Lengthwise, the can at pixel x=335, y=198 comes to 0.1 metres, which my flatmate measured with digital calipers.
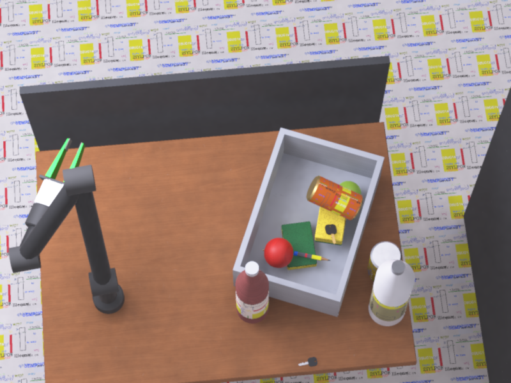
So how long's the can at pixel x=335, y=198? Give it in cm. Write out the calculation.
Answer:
True size ~ 10.0 cm, as given
So the length is 10.0 cm.
